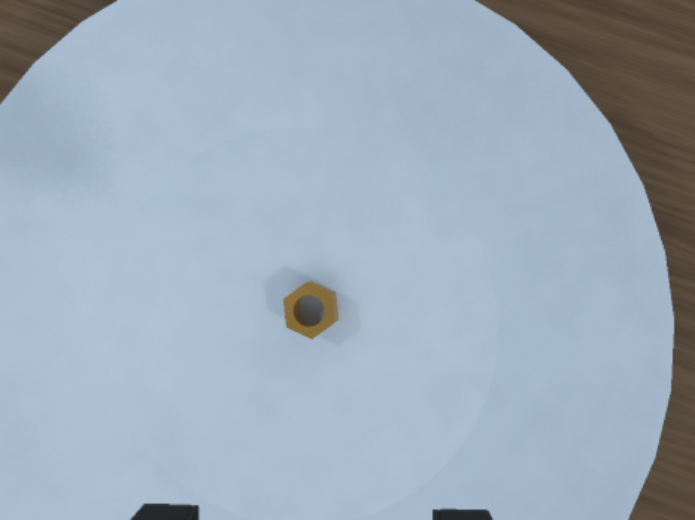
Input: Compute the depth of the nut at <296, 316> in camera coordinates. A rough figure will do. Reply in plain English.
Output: Along the camera's viewing axis, the nut at <296, 316> is 0.23 m out.
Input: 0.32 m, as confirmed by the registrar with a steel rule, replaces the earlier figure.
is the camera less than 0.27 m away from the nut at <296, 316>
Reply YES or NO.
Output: NO
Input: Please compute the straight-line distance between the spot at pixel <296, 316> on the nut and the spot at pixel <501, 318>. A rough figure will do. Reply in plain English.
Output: A straight line from the spot at pixel <296, 316> on the nut to the spot at pixel <501, 318> would be 0.09 m long.
